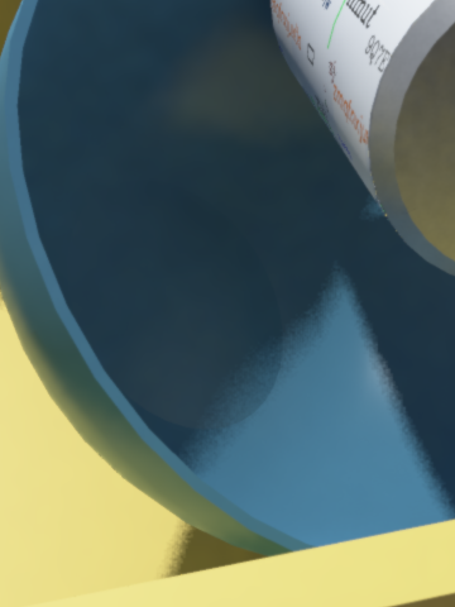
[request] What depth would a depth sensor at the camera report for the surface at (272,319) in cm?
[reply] 40.5 centimetres
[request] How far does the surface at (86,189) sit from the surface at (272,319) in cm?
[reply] 6.6 centimetres
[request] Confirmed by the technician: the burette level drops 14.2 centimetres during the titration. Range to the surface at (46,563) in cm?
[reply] 41.8 centimetres
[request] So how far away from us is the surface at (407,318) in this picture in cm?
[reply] 41.1 centimetres
